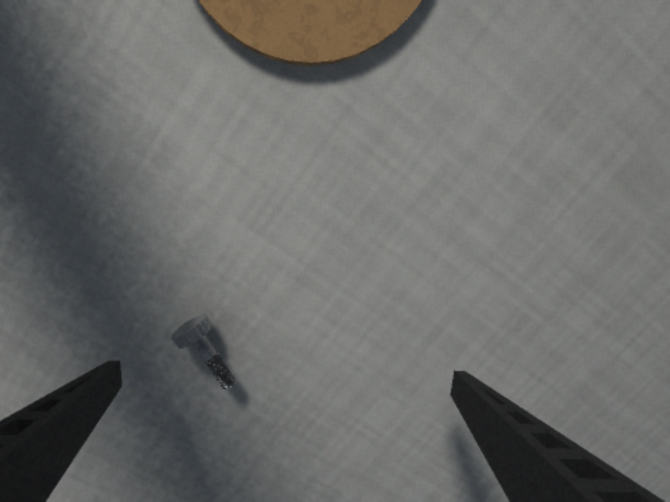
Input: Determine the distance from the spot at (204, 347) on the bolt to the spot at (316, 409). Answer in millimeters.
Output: My estimate is 56 mm.
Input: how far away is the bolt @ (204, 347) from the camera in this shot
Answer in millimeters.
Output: Looks like 123 mm.
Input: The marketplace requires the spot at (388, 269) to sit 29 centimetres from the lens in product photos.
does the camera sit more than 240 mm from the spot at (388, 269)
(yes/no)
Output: no
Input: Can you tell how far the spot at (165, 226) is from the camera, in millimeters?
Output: The depth is 120 mm.
